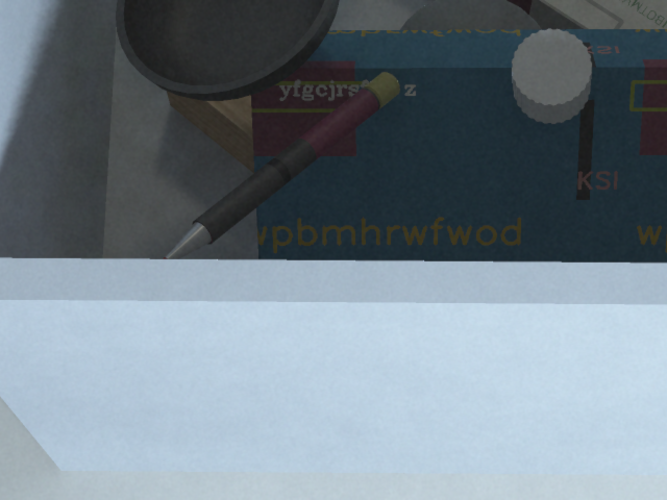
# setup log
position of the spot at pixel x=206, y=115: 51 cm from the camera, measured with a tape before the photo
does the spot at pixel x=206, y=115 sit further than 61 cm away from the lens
No

